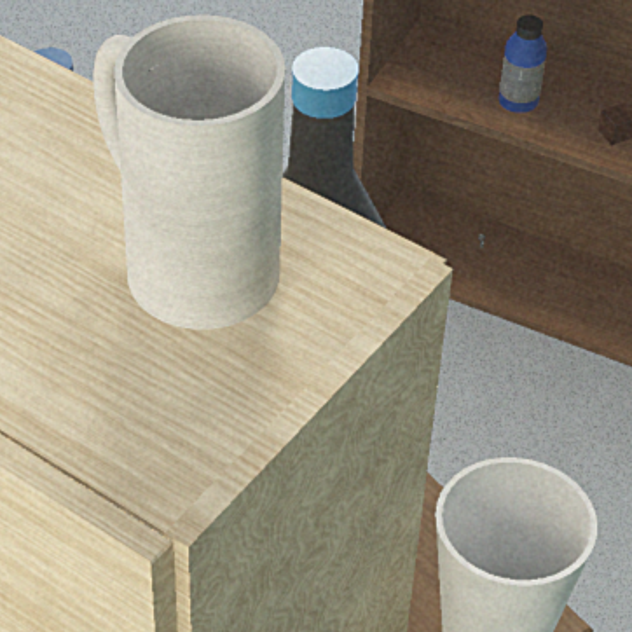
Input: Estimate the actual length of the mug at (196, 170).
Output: ~12.7cm
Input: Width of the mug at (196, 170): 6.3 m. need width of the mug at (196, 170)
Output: Roughly 6.3cm. The 6.3 m figure must have the wrong number or unit.
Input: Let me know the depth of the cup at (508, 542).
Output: ~99.3cm
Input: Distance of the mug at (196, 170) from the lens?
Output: ~70.8cm
